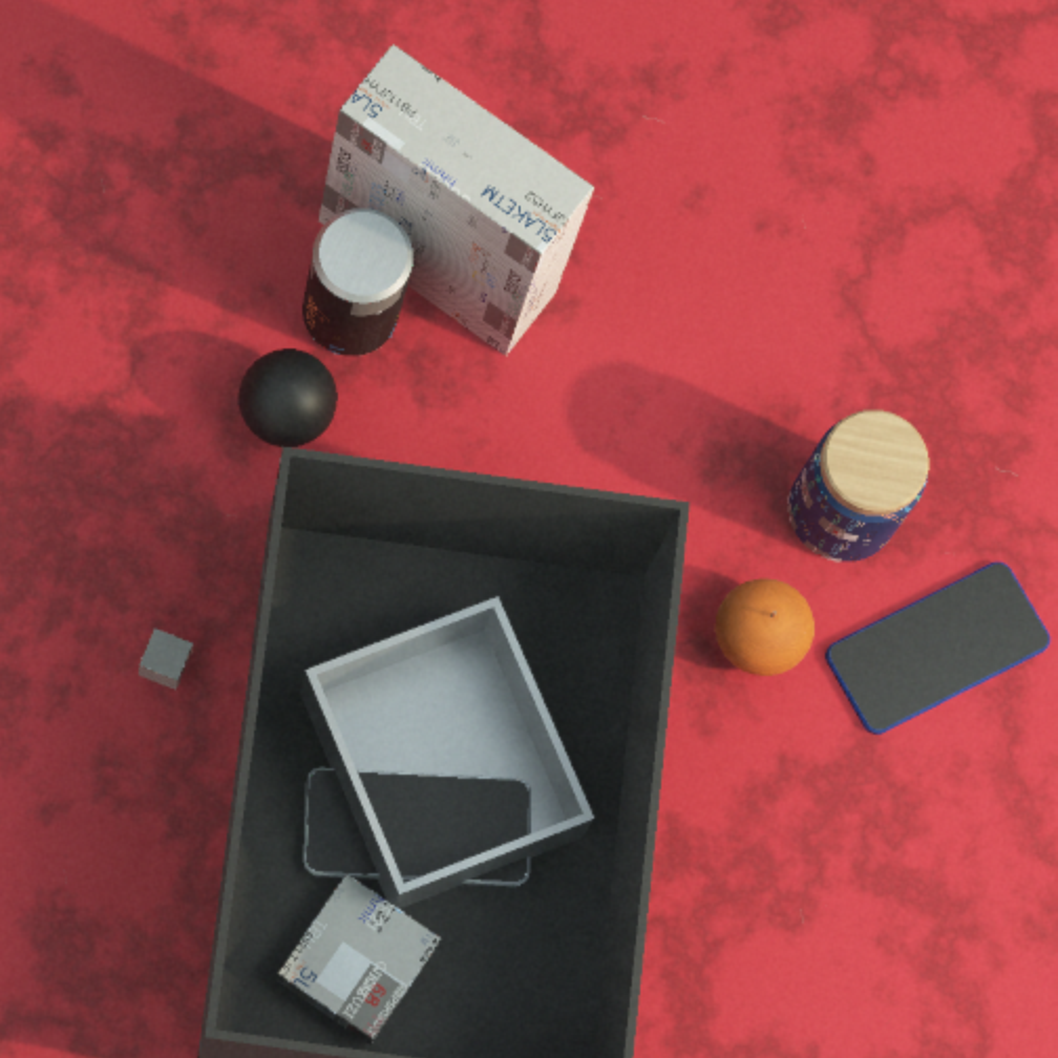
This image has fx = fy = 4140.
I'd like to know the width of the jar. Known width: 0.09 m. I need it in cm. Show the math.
Actual span ≈ 9.0 cm (your figure)
No estimate is needed, so the answer is 9.0 cm.
